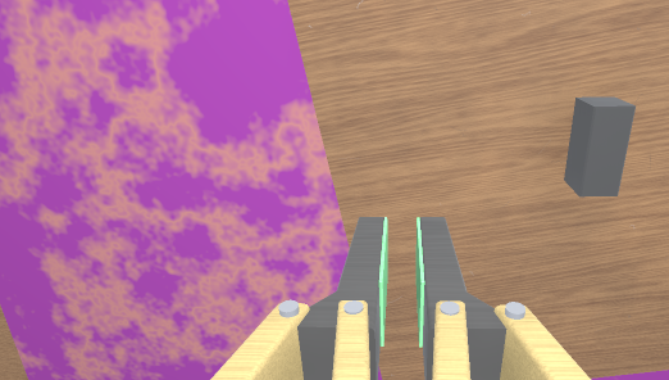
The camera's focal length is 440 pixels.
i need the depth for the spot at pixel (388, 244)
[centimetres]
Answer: 32 cm
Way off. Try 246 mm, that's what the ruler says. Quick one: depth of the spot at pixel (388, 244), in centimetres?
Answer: 24.6 cm
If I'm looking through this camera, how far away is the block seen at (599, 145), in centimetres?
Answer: 18.4 cm
